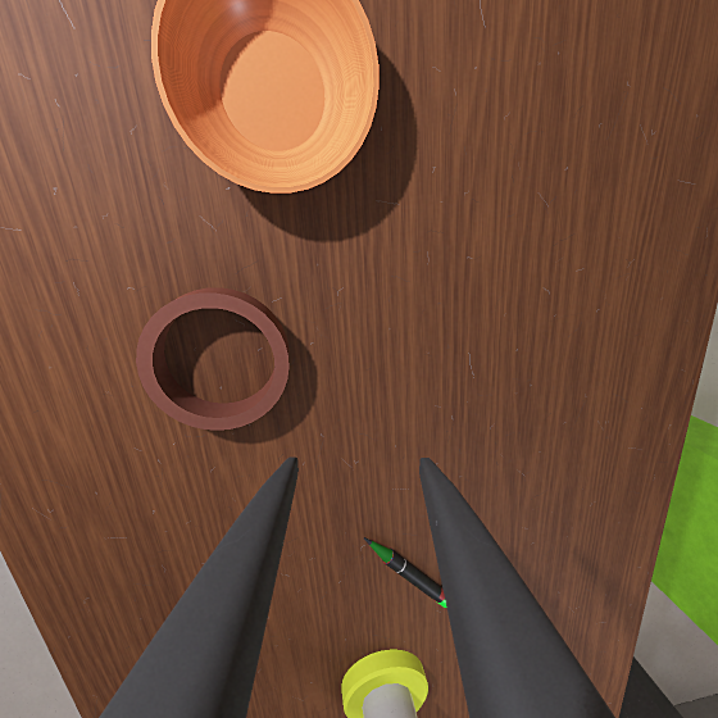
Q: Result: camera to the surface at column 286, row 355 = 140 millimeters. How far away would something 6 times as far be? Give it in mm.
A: 840 millimeters
